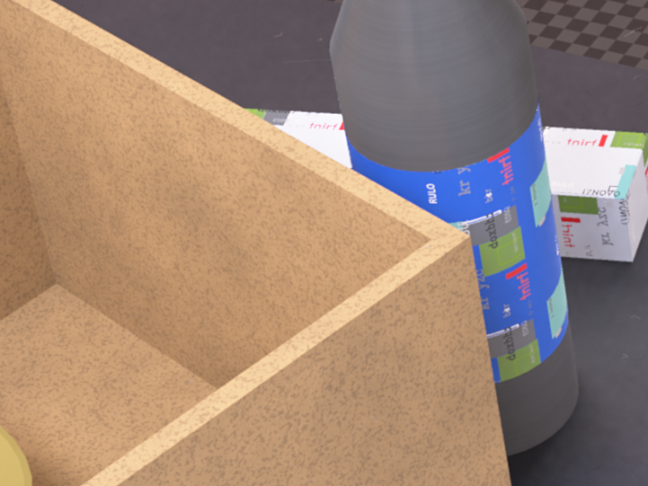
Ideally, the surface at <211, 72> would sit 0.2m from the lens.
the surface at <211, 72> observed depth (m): 1.56
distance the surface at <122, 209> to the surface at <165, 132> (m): 0.08
